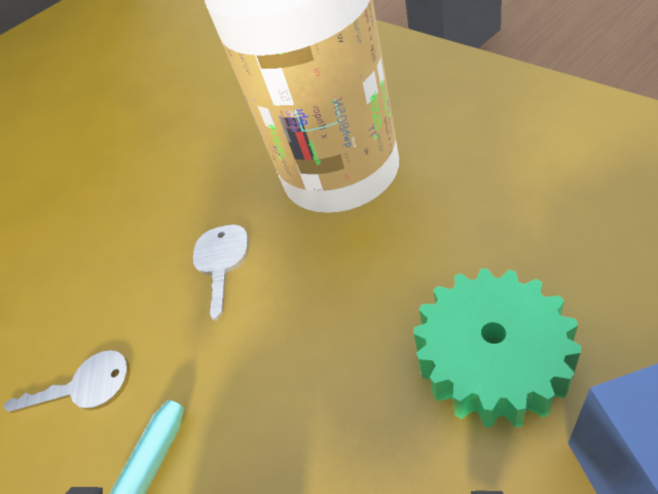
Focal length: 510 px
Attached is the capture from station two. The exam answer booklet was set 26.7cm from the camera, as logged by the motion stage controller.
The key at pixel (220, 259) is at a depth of 23.8cm.
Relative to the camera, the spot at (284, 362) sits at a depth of 20cm.
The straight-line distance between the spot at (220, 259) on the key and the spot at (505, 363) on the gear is 13.5cm.
